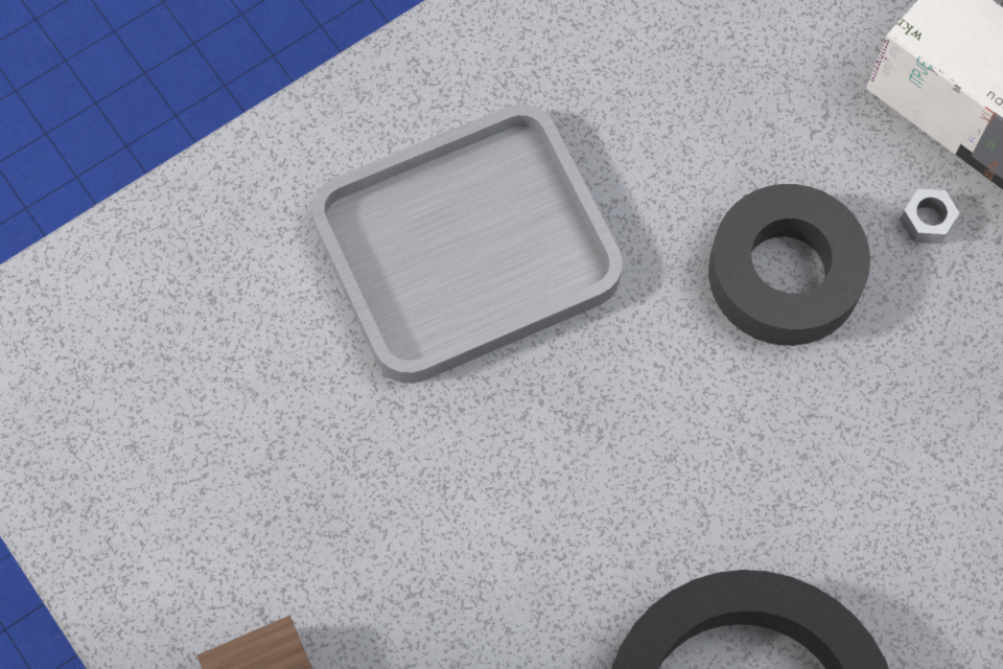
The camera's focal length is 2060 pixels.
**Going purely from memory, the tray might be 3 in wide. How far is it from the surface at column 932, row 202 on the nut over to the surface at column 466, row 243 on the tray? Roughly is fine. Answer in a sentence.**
The straight-line distance between the surface at column 932, row 202 on the nut and the surface at column 466, row 243 on the tray is 7 in.

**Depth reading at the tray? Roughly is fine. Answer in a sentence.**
The tray sits 33 in from the camera.

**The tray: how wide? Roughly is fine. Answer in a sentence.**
Width-wise, the tray comes in at 4 in.

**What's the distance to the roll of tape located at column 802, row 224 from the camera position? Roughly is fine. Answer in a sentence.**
The range from the camera to the roll of tape located at column 802, row 224 is 32 in.

